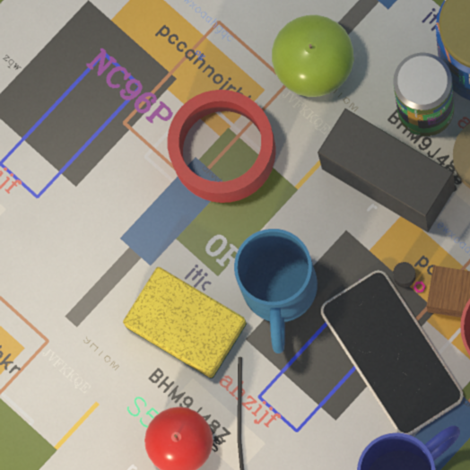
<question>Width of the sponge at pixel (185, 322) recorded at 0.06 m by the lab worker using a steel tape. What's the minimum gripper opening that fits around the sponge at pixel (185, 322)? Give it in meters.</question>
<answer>0.06</answer>
